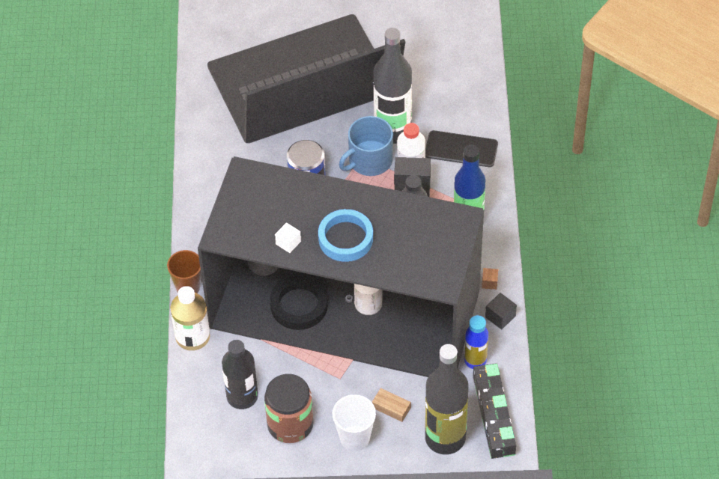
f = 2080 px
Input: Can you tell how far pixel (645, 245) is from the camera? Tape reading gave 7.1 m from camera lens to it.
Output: 7.1 m.
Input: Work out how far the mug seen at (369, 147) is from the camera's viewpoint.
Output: Approx. 5.8 m.
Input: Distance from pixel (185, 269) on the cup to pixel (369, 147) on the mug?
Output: Approx. 0.6 m.
